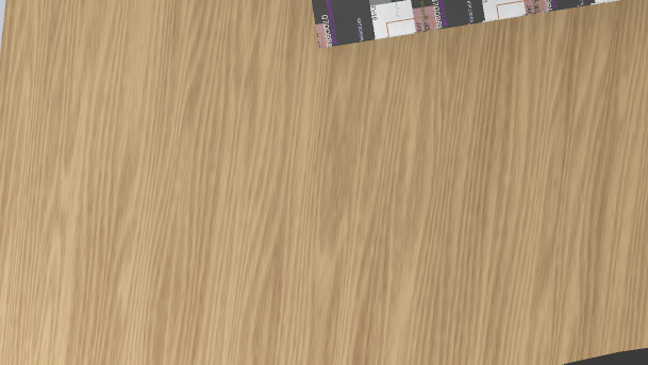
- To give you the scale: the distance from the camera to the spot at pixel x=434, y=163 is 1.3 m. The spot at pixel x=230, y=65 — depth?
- The depth is 1.3 m.
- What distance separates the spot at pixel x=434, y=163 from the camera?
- It's 1.3 m.
